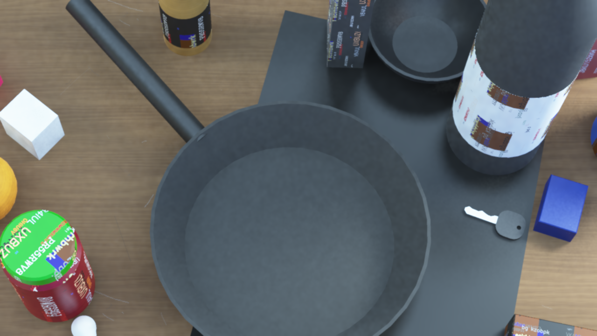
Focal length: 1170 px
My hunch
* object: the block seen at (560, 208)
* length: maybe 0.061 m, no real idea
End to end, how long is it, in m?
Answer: Approximately 0.053 m
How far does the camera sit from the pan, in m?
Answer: Approximately 1.043 m
